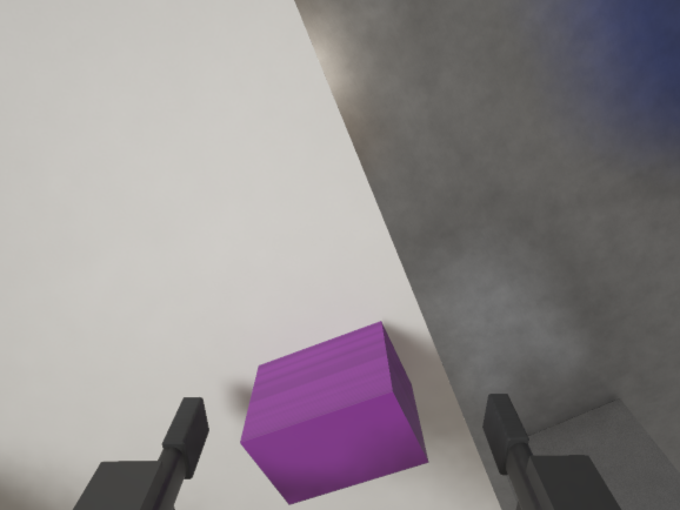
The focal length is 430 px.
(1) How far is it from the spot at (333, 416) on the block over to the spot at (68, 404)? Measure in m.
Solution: 0.11 meters
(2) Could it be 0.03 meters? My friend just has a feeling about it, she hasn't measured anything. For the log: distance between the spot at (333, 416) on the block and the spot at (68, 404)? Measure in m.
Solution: 0.11 meters
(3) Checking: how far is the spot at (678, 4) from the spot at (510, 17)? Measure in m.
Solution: 0.33 meters
